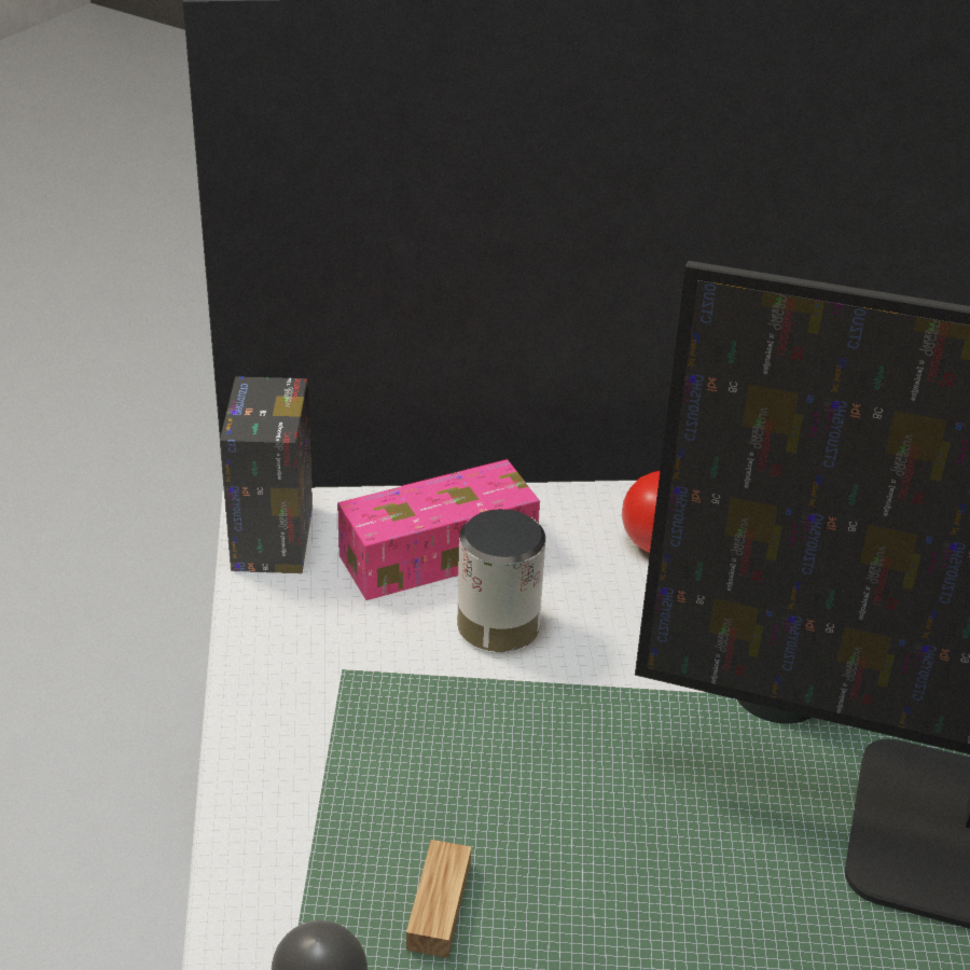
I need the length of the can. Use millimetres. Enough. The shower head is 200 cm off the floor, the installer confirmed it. 126 mm
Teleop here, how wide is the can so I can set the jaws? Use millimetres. 72 mm
